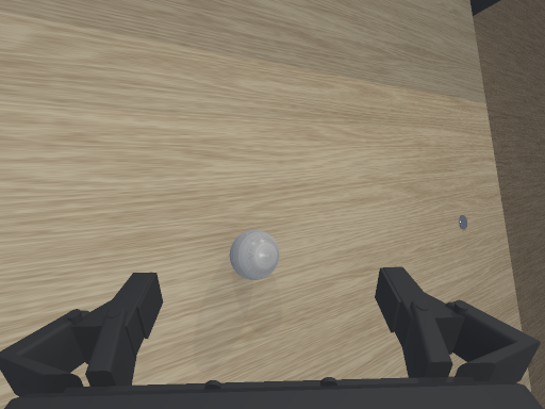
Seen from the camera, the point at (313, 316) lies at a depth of 29cm.
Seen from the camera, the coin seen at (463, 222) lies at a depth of 46cm.
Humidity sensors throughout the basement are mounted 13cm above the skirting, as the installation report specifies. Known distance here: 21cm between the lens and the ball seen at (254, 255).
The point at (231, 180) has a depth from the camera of 24cm.
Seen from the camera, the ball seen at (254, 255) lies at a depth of 21cm.
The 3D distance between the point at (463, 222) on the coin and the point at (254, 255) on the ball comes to 36cm.
